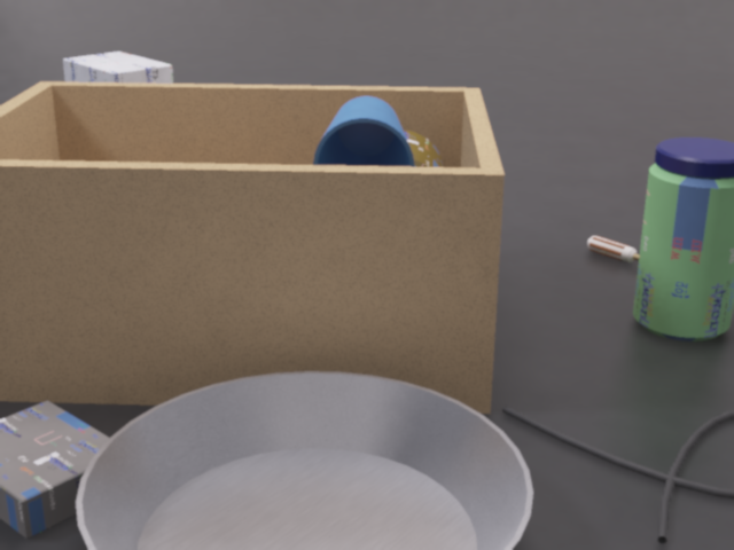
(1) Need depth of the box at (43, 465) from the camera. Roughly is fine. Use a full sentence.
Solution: The camera sees the box at (43, 465) at a depth of 59 cm.
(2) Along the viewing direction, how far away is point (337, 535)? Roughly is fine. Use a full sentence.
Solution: In camera coordinates, point (337, 535) has a depth of 57 cm.
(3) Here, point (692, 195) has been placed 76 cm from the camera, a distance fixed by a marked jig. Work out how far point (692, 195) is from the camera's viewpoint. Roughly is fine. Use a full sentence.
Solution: The range from the camera to point (692, 195) is 76 cm.
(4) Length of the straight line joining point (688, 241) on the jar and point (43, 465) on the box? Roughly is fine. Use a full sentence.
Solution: Taking depth into account, point (688, 241) on the jar and point (43, 465) on the box are 48 cm apart.
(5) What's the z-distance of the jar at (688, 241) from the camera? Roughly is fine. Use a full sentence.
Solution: Seen from the camera, the jar at (688, 241) lies at a depth of 77 cm.
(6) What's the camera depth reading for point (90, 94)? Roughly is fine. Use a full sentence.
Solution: Along the camera's viewing axis, point (90, 94) is 88 cm out.
